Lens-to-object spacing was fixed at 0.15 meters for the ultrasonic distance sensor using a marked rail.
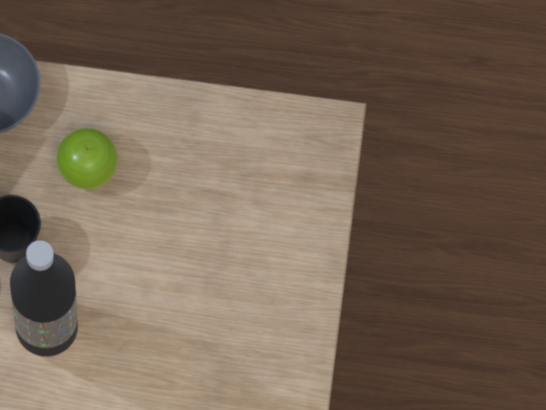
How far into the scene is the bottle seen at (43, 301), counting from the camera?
about 3.68 meters

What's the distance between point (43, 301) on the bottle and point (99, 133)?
about 0.3 meters

